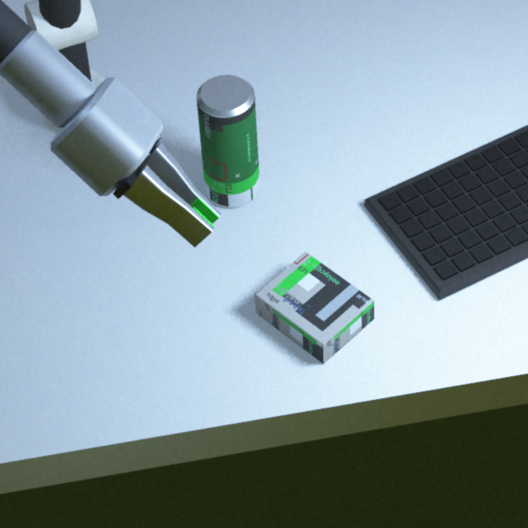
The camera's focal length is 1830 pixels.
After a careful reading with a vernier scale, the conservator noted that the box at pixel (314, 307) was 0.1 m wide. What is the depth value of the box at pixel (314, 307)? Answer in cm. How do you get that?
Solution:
Actual size = 10.0 cm (given)
Opposite edges: (275, 277), (354, 336)
Size in pixels = sqrt((354 - 275)^2 + (336 - 277)^2) = 99 px
Distance from the camera = focal length * actual size / size in pixels = 1830 * 10.0 / 99 = 184.8 cm
